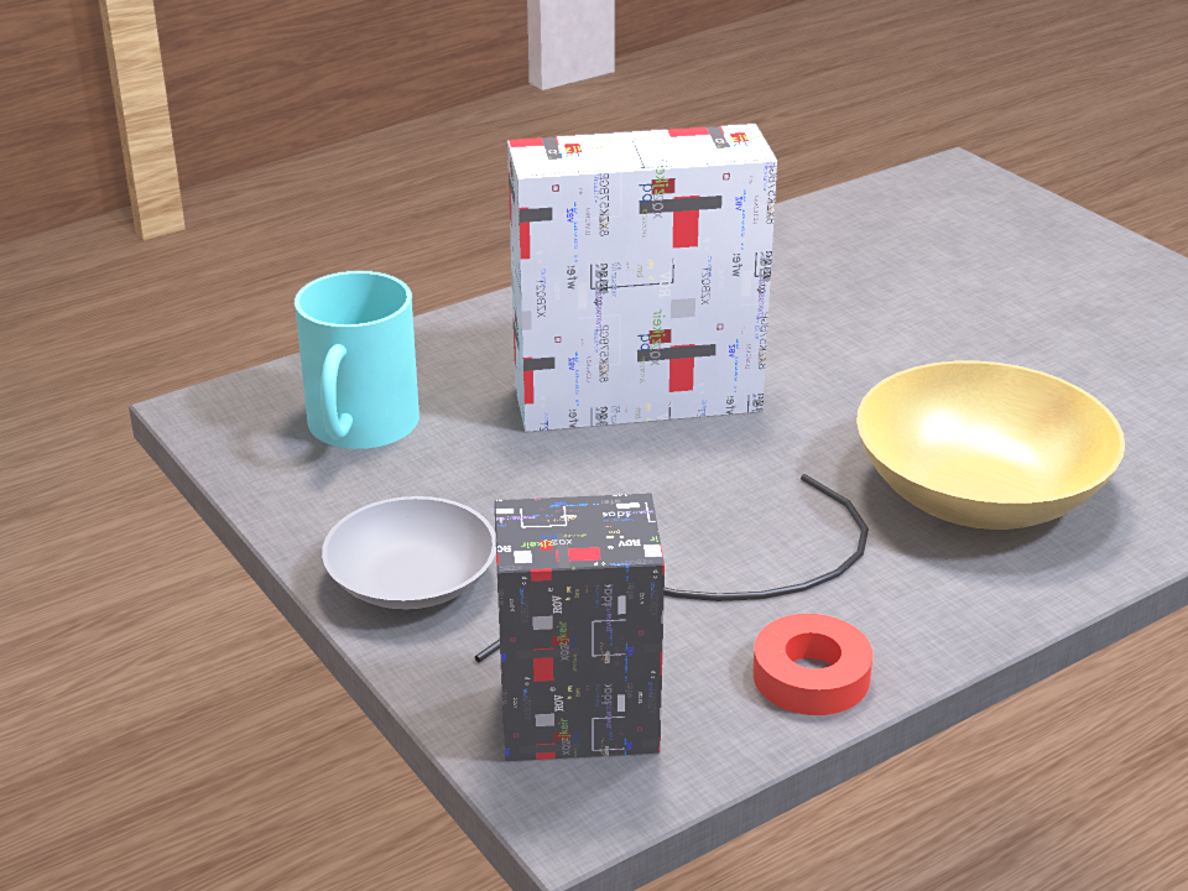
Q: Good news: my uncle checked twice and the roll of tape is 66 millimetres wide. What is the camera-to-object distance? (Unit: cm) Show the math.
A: Actual size = 6.6 cm (your figure)
Edges: (754, 664), (871, 664)
Size in the image = 871 − 754 = 117 px
Focal length ≈ 1790 px
Distance = focal length × actual size / size in the image = 1790 × 6.6 / 117 = 101.0 cm
